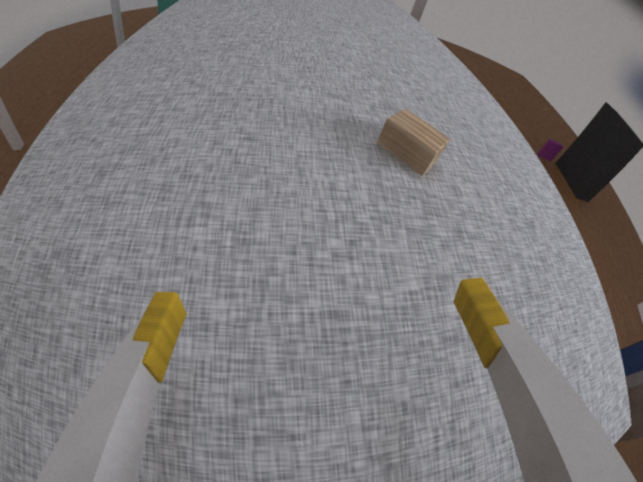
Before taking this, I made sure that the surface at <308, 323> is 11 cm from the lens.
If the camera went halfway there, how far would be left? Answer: Going by the figure you gave, it's 5.5 cm.
